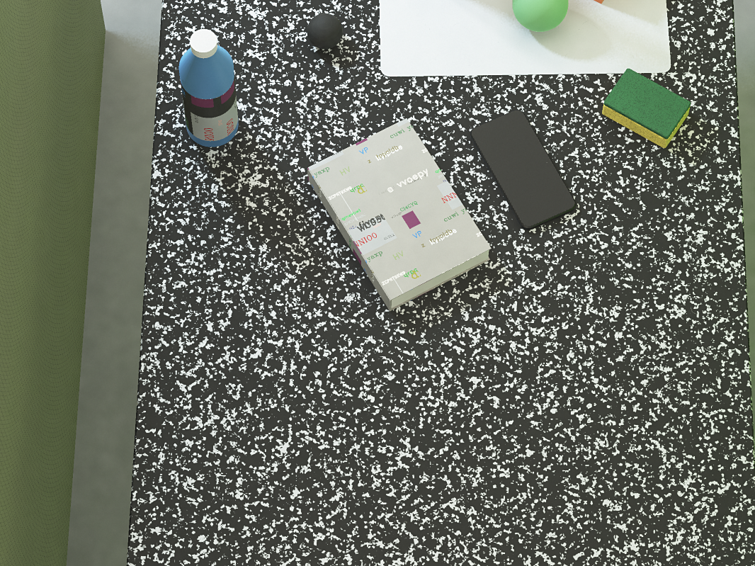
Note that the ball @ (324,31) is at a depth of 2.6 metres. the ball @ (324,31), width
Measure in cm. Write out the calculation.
Distance = 260.0 cm (given)
Edge pixels: (307, 31), (342, 31)
Size in pixels = 342 - 307 = 35 px
Focal length ~ 2540 px
Physical size = distance * size in pixels / focal length = 260.0 * 35 / 2540 = 3.6 cm
